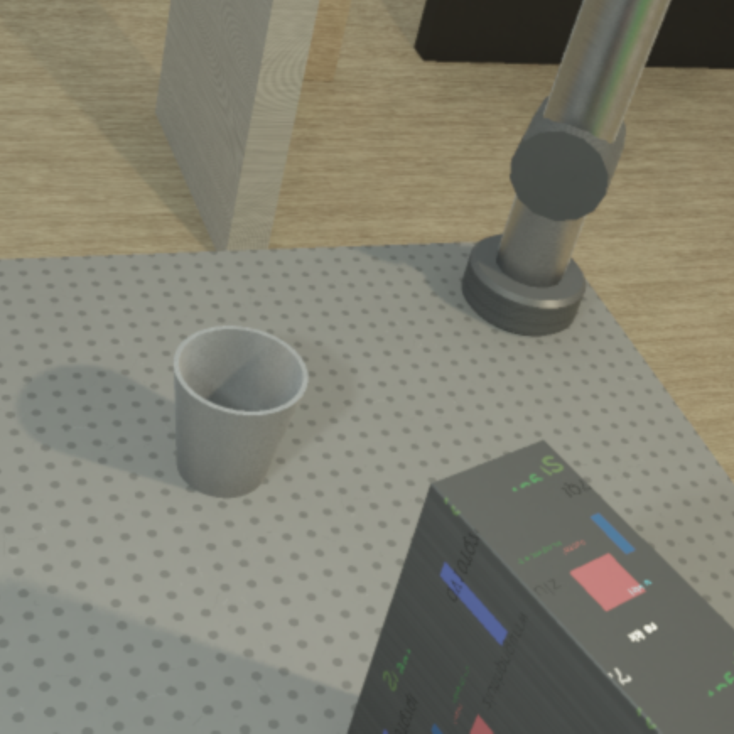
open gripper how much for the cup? 7 cm.
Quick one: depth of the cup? 88.8 cm.
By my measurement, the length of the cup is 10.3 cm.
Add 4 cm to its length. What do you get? 14.3 cm.
